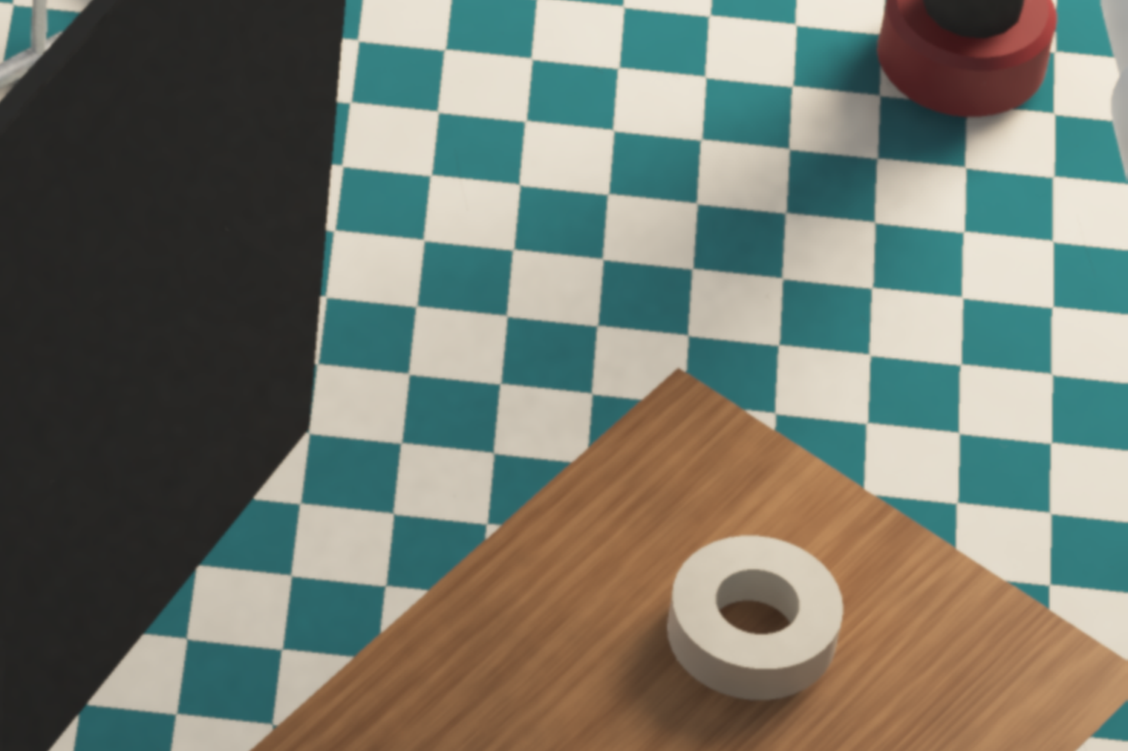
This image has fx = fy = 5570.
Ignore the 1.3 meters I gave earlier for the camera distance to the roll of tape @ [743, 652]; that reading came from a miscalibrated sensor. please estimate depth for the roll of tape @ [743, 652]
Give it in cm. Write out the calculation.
Physical size ≈ 6.4 cm
Opposite edges: (670, 604), (838, 632)
Size in pixels = √((838 - 670)² + (632 - 604)²) = 170 px
Depth = focal length × physical size / size in pixels = 5570 × 6.4 / 170 = 209.7 cm
